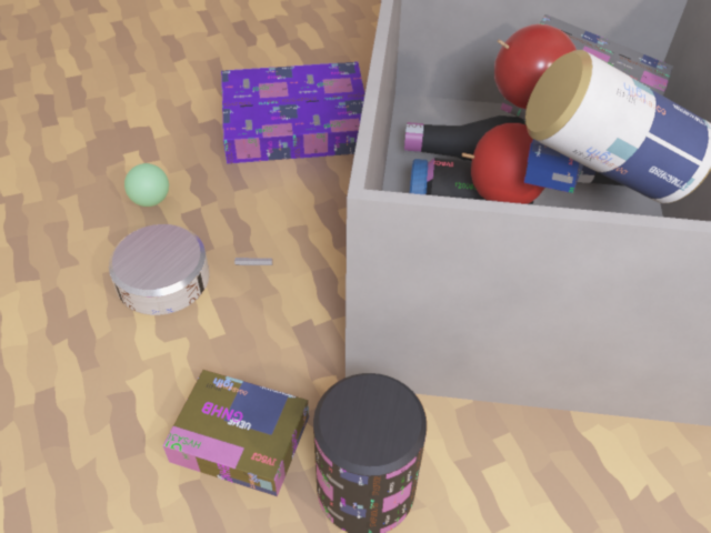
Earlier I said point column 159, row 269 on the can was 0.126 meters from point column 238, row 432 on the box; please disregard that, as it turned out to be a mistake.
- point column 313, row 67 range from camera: 0.857 meters
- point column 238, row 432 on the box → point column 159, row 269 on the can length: 0.175 meters
